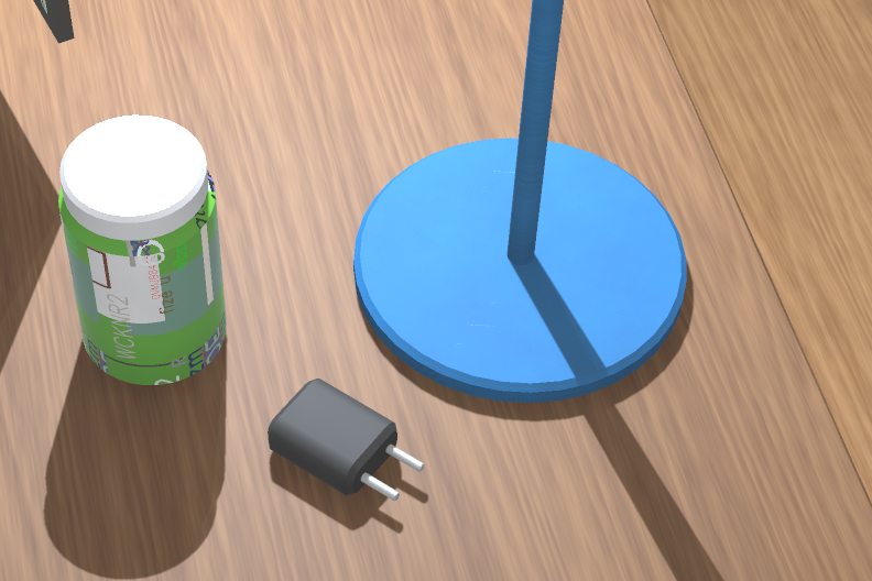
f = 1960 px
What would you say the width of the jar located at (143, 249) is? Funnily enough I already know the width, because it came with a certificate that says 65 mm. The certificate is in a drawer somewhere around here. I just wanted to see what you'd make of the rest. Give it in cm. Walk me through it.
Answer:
True size = 6.5 cm (from the question)
There's nothing to calculate: the width is 6.5 cm.
